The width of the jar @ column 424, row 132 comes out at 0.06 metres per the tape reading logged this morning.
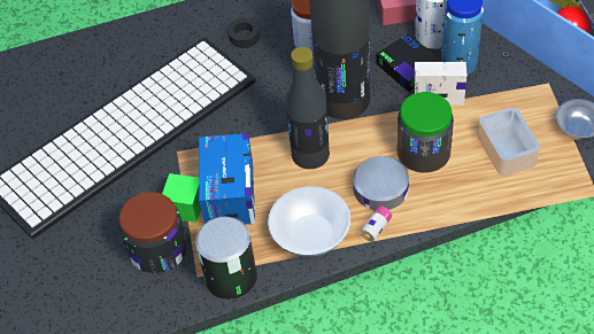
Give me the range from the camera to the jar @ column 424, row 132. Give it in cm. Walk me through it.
Real size ≈ 6.0 cm (your figure)
Opposite edges: (398, 132), (452, 132)
Apparent size = 452 - 398 = 54 px
Focal length ≈ 1070 px
Depth = focal length × real size / apparent size = 1070 × 6.0 / 54 = 118.9 cm
